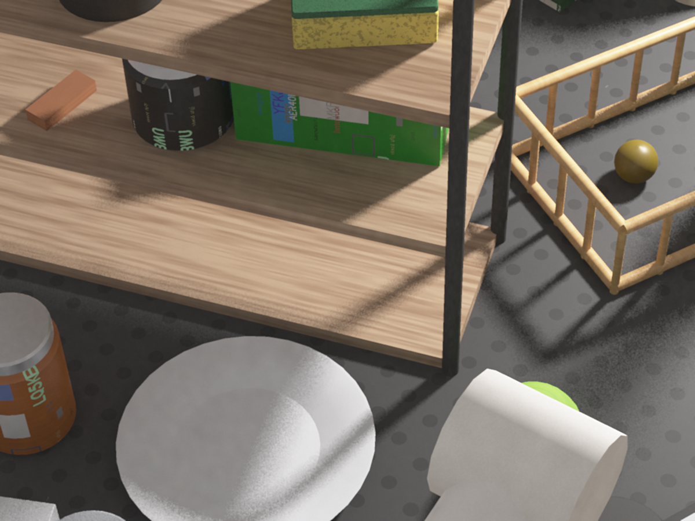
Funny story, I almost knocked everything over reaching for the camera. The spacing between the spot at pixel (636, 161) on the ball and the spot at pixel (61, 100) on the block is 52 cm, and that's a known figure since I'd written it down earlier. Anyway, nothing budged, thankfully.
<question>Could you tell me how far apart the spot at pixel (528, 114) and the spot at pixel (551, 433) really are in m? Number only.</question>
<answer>0.751</answer>
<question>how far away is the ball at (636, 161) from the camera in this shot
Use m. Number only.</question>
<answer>1.591</answer>
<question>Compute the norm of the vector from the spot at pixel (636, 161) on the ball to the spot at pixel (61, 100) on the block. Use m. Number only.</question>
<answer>0.52</answer>
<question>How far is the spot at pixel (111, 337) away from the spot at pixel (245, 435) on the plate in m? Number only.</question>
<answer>0.162</answer>
